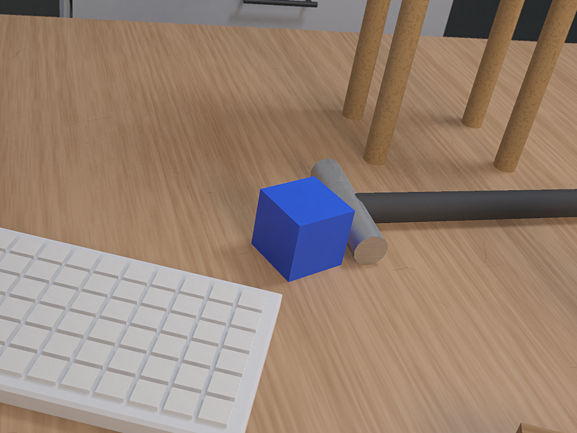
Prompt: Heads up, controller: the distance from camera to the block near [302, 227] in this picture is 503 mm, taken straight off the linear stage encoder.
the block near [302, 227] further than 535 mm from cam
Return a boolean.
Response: False

